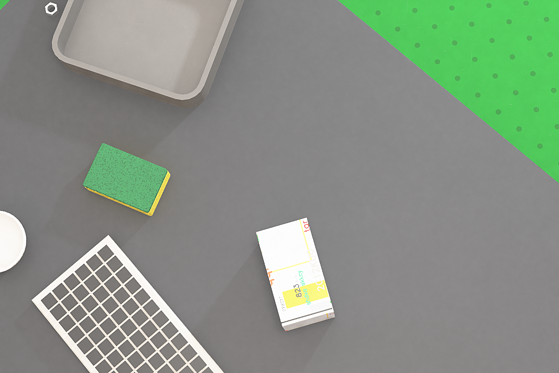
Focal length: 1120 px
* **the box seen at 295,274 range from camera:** 1.4 m
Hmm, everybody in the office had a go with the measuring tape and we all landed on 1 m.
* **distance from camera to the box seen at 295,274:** 1 m
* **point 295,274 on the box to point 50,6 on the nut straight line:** 0.4 m
